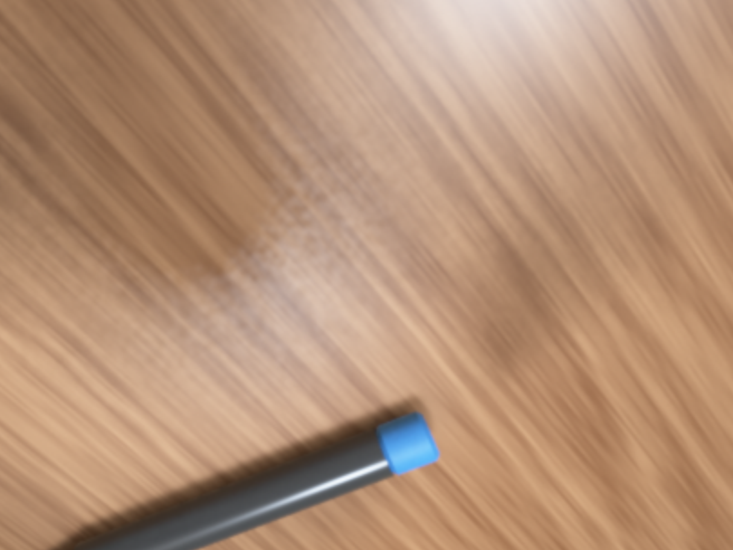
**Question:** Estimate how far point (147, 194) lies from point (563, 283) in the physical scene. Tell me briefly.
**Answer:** Just about 8.4 centimeters.

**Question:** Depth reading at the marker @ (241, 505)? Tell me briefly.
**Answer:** That's 13.2 centimeters.

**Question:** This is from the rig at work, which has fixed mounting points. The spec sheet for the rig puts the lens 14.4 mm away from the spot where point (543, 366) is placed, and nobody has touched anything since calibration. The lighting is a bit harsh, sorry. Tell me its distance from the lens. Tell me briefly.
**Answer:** About 14.4 centimeters, going by the photo. Is 14.4 mm a typo?

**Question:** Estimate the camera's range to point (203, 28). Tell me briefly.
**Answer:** Close to 10.9 centimeters.

